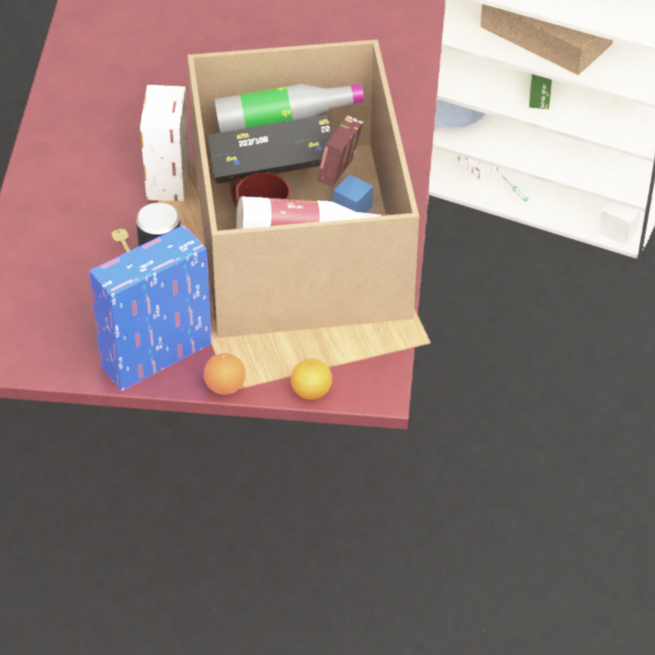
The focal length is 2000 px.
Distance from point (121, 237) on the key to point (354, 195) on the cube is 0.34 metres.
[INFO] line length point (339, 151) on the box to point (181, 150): 0.26 metres
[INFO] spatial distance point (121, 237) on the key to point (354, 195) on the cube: 0.34 metres
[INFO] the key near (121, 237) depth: 2.87 metres
